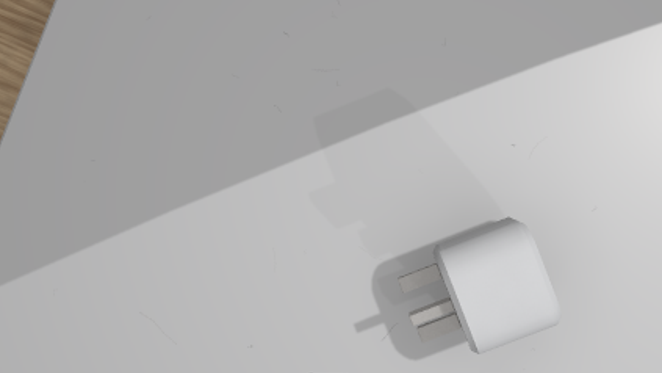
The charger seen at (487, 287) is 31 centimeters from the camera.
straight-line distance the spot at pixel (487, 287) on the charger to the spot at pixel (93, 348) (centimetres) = 21.3
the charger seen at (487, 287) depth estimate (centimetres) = 31
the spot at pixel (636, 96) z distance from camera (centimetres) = 35.1
